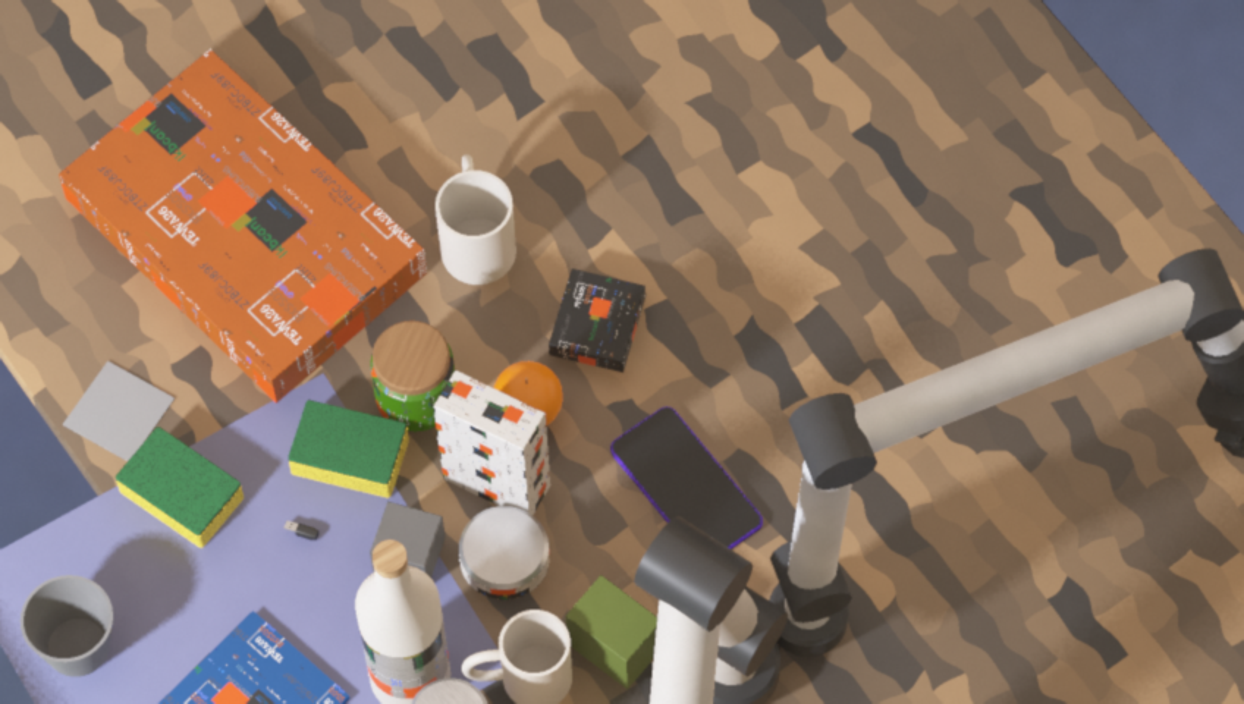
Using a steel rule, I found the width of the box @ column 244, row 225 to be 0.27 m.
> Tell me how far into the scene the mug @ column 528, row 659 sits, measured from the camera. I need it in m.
4.98 m
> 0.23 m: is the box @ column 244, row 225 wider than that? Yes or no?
yes
